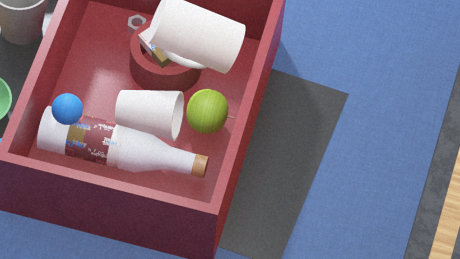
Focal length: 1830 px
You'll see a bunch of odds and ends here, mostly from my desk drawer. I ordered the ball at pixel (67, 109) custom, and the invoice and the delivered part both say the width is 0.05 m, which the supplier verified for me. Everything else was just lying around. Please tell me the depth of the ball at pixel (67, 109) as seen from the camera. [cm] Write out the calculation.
Actual span ≈ 5.0 cm (from the question)
Edges: (51, 109), (82, 109)
Apparent span = 82 − 51 = 31 px
Distance = focal length × actual span ÷ apparent span = 1830 × 5.0 ÷ 31 = 295.2 cm
